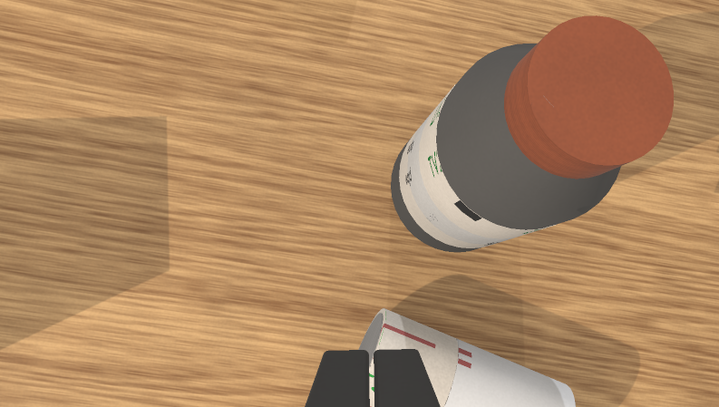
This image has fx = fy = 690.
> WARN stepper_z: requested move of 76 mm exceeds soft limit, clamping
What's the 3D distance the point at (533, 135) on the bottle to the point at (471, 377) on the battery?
It comes to 85 mm.
